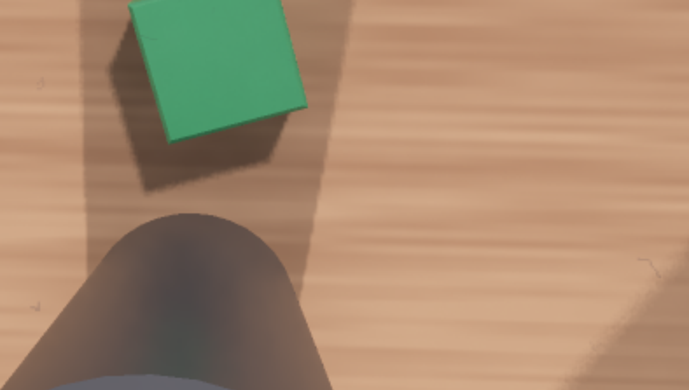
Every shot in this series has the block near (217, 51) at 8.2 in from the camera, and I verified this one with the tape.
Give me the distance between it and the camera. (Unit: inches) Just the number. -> 8.2
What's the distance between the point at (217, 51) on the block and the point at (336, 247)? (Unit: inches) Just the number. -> 2.4
